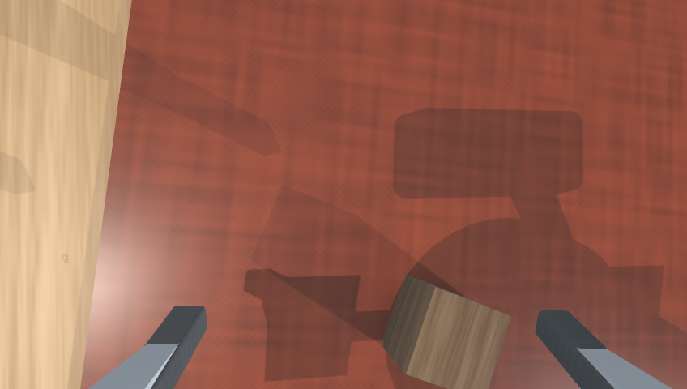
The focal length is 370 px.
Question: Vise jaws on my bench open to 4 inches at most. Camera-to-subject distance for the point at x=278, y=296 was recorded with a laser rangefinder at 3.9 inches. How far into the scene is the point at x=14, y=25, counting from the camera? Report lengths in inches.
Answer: 3.7 inches

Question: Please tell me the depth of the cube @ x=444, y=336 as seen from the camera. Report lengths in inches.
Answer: 3.3 inches

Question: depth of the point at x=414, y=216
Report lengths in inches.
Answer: 4.2 inches

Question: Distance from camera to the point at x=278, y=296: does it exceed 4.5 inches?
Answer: no

